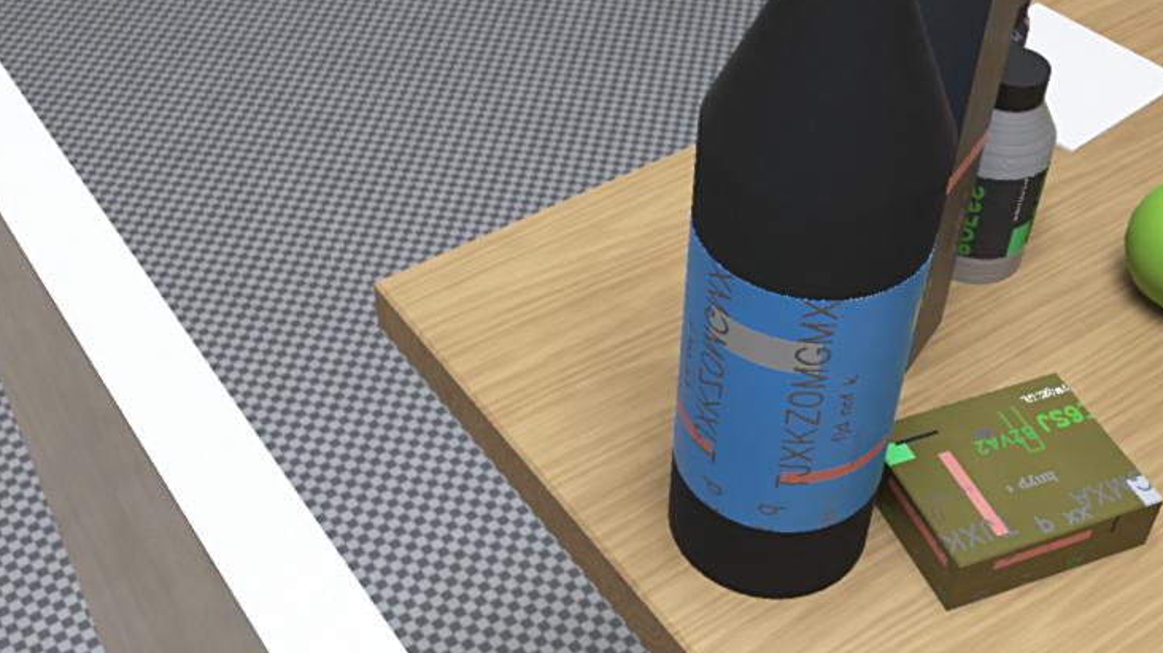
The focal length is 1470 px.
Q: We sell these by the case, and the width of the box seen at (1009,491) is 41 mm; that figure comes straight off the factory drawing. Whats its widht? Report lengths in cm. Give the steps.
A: Actual size ≈ 4.1 cm (from the question)
So the width is 4.1 cm.
